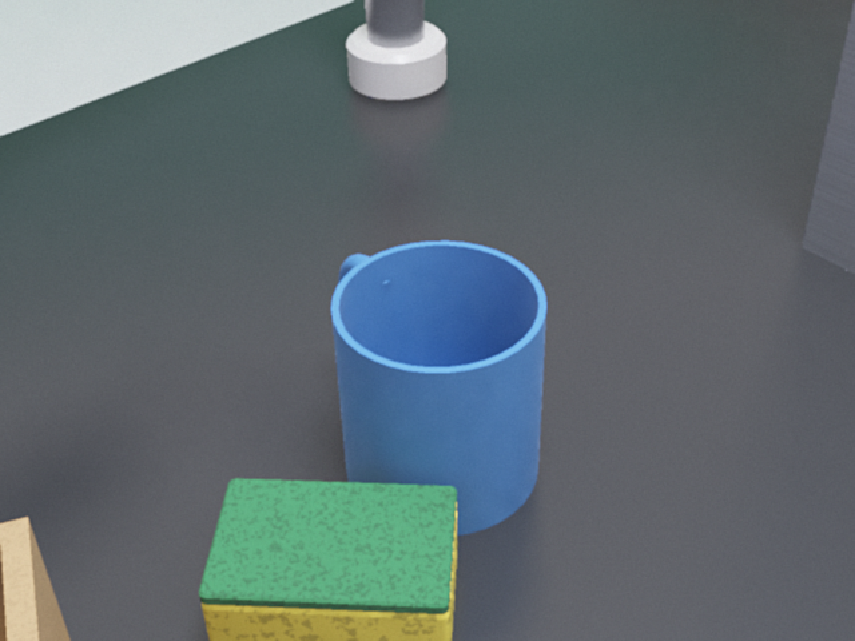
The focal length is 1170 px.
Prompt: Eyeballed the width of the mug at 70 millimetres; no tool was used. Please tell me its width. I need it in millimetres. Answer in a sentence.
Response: In reality, the mug is 84 millimetres wide.

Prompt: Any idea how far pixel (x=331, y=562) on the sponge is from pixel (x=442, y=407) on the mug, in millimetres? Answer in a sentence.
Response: A straight line from pixel (x=331, y=562) on the sponge to pixel (x=442, y=407) on the mug would be 73 millimetres long.

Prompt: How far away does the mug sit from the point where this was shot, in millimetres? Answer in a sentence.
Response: The distance from the camera to the mug is 458 millimetres.

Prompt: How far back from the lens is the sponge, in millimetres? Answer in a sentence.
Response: The distance between the lens and the sponge is 448 millimetres.

